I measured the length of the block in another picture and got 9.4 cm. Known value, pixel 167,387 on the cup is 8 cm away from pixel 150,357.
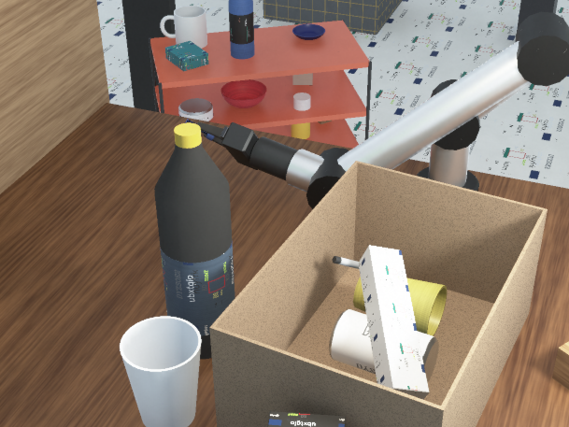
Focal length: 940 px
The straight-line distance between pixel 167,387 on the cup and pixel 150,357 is 8 cm.
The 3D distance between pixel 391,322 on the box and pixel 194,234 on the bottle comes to 25 cm.
